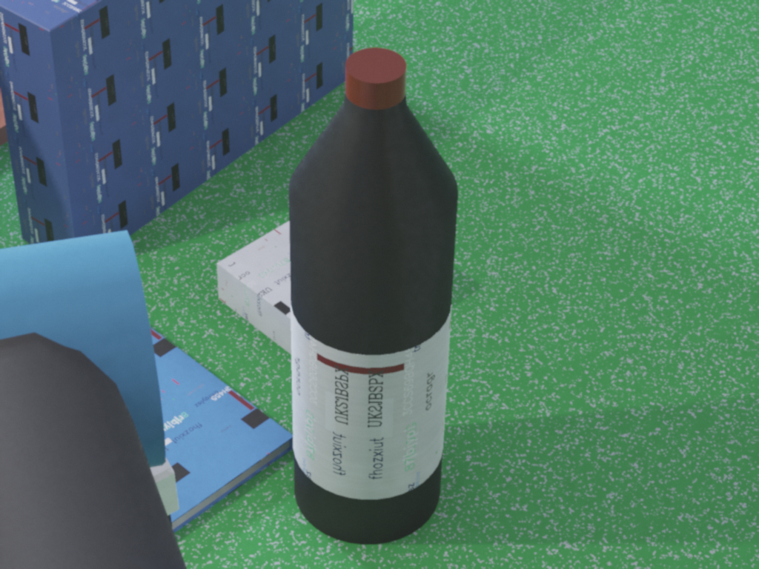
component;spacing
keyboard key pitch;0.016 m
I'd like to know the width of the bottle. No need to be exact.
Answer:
approximately 0.09 m
